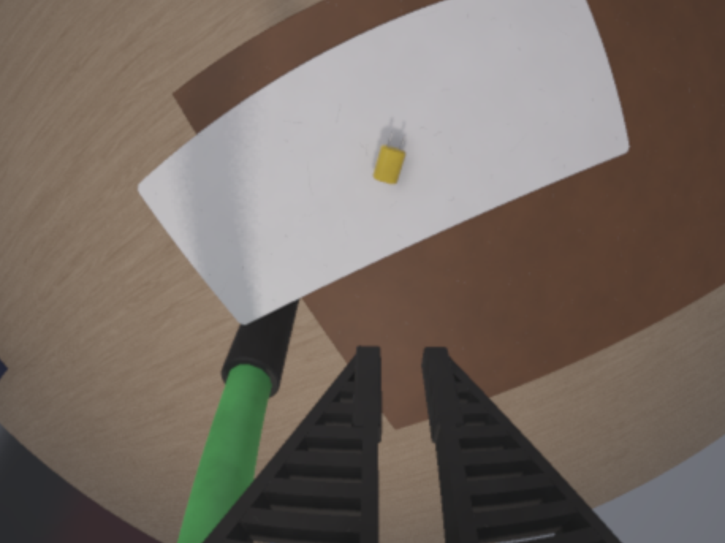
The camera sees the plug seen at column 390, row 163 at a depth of 34.3cm.
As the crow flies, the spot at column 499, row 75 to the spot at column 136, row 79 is 132.8cm.
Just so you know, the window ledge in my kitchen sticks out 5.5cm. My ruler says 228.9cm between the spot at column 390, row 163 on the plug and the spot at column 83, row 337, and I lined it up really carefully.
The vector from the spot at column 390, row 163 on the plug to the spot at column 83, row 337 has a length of 228.9cm.
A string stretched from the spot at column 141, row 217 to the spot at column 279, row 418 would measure 140.7cm.
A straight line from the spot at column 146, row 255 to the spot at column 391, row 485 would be 237cm long.
